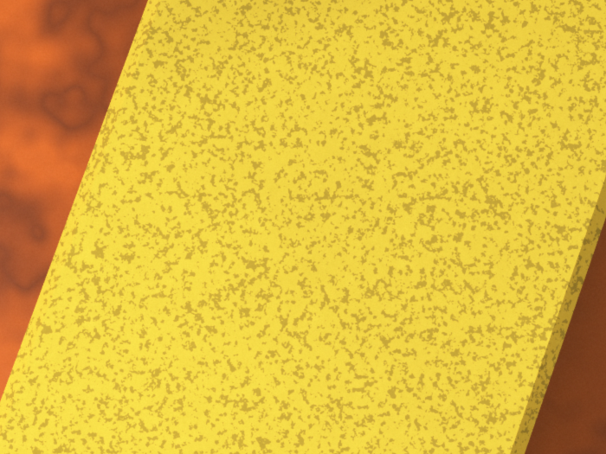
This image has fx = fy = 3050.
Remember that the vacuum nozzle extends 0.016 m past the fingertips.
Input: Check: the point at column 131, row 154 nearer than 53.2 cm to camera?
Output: Yes.
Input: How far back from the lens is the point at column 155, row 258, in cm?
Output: ~43.4 cm.
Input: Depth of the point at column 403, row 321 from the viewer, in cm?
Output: ~43.3 cm.
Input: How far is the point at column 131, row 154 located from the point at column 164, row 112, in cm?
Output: ~0.8 cm.
